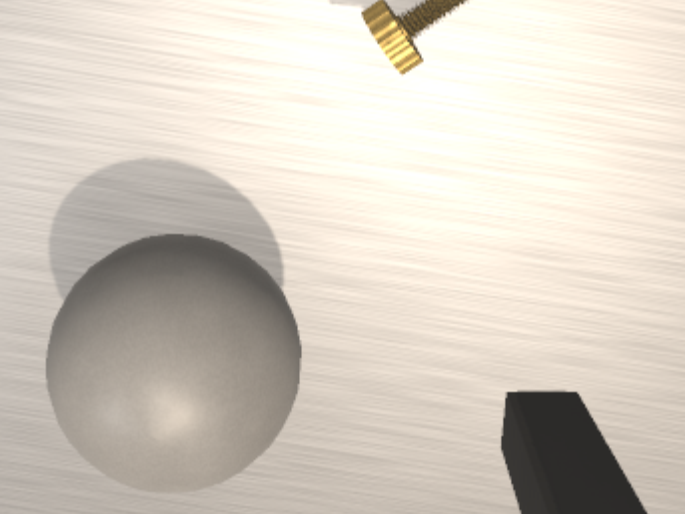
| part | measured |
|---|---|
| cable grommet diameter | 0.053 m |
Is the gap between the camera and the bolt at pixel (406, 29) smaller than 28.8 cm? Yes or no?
Yes
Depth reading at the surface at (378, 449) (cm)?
28.5 cm
